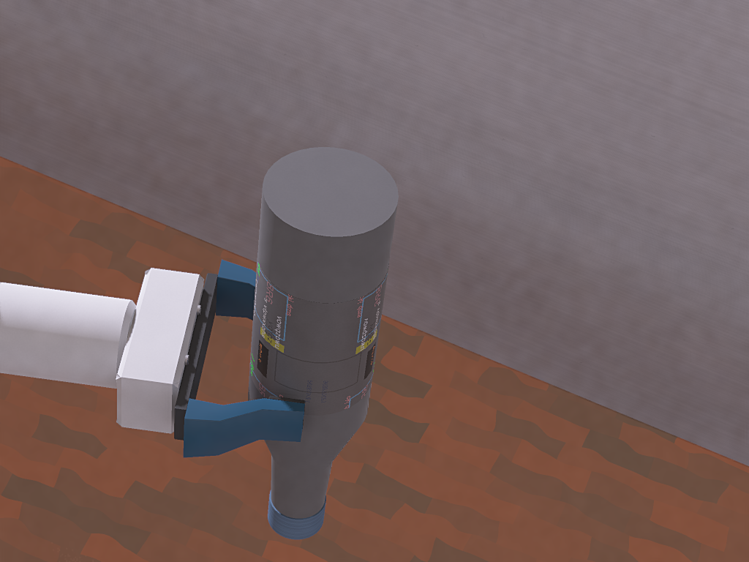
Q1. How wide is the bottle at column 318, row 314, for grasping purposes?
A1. 5.9 cm.

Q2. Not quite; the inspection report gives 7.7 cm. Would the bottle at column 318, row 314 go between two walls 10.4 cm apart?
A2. Yes.

